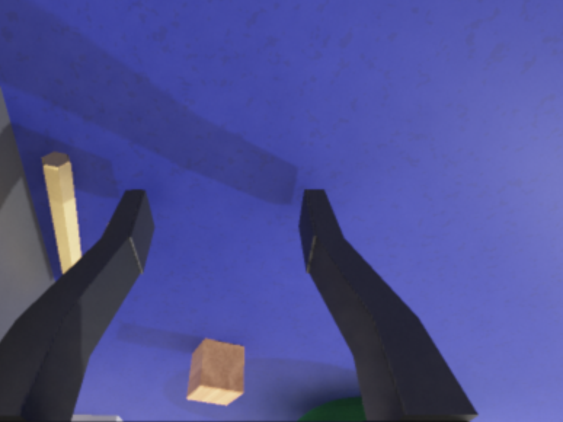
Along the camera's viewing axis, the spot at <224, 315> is 19.3 centimeters out.
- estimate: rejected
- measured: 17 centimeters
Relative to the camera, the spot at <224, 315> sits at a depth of 17 centimeters.
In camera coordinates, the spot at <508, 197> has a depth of 11.6 centimeters.
